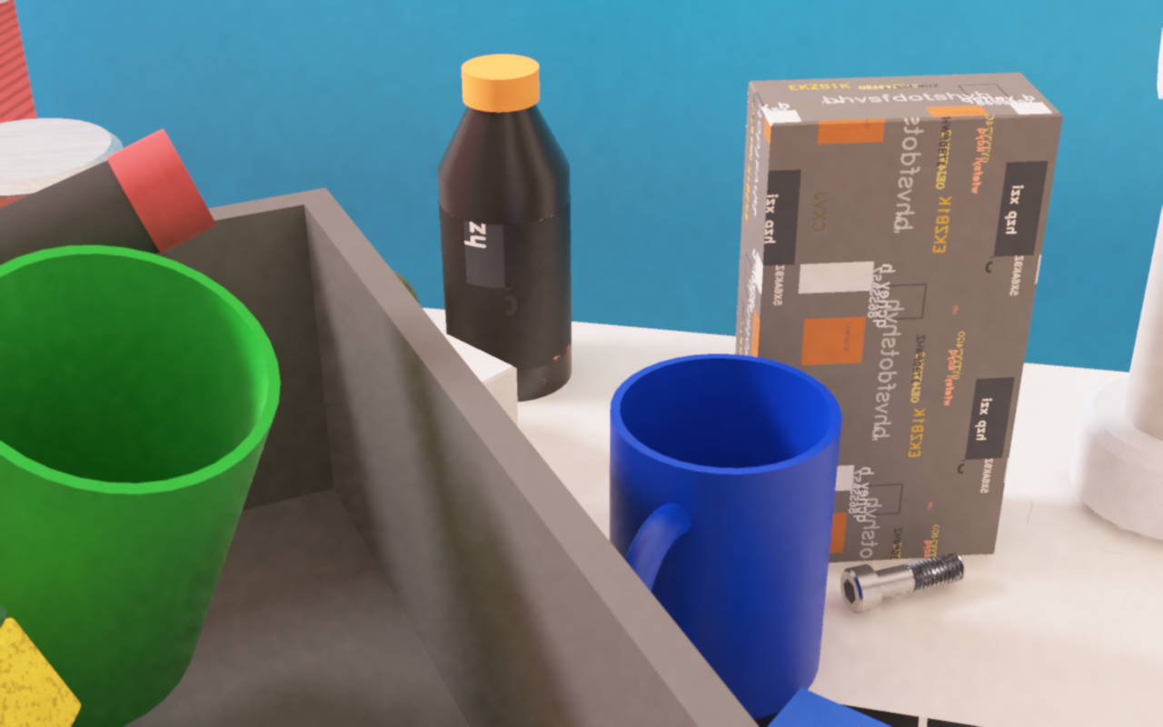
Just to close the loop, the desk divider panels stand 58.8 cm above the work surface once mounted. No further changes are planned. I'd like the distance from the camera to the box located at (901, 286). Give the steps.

Real size ~ 17.0 cm
Edges: (882, 559), (906, 76)
Size in pixels = sqrt((906 - 882)**2 + (559 - 76)**2) = 484 px
Focal length ~ 1530 px
Distance = focal length * real size / size in pixels = 1530 * 17.0 / 484 = 53.7 cm
